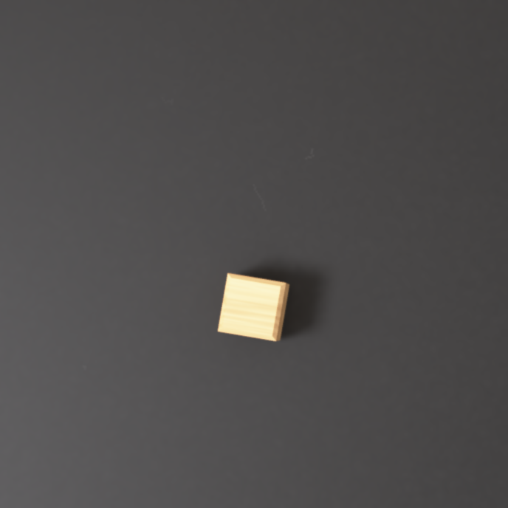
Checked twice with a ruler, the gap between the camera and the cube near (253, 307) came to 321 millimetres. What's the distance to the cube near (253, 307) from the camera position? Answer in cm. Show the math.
Depth = 32.1 cm (from the question)
Answer: 32.1 cm
